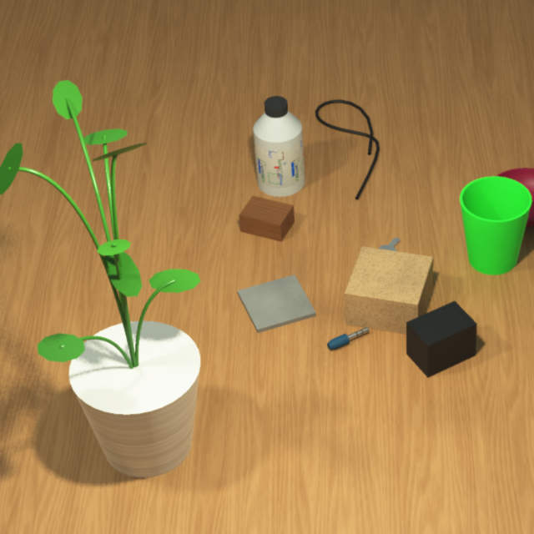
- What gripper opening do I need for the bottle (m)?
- around 0.06 m
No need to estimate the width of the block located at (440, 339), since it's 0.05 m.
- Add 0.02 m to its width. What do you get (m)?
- 0.07 m
